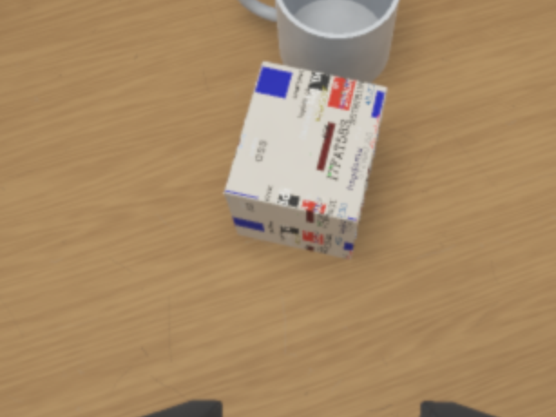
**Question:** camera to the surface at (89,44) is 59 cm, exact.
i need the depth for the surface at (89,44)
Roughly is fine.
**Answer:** 59 cm

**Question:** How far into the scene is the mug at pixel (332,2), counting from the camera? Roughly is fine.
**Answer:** 59 cm

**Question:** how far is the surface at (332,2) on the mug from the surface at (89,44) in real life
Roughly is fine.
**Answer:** 19 cm

